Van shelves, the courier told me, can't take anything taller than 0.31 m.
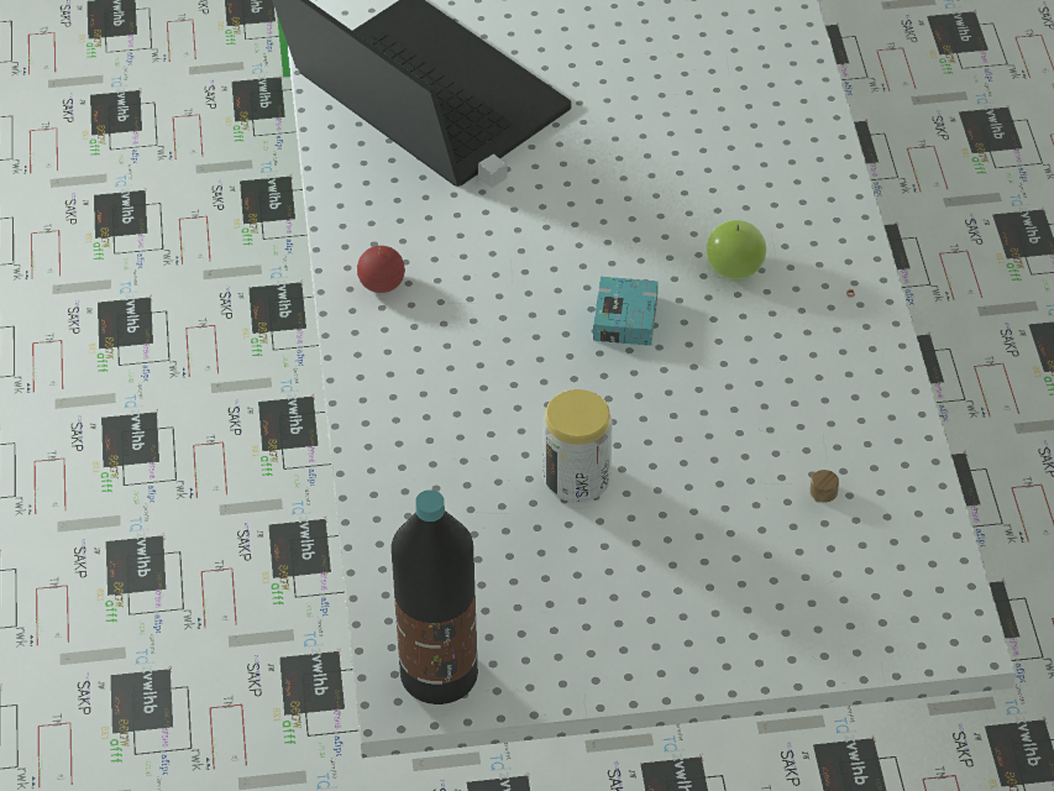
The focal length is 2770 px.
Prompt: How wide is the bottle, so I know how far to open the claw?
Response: approximately 0.09 m

